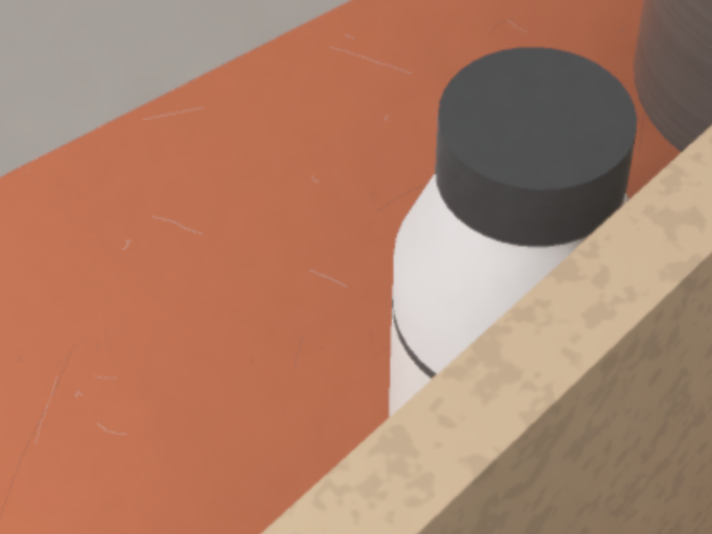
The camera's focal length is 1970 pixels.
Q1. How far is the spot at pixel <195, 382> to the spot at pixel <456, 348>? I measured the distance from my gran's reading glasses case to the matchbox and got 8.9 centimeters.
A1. 10.1 centimeters

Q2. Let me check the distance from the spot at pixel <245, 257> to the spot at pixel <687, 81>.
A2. 10.3 centimeters

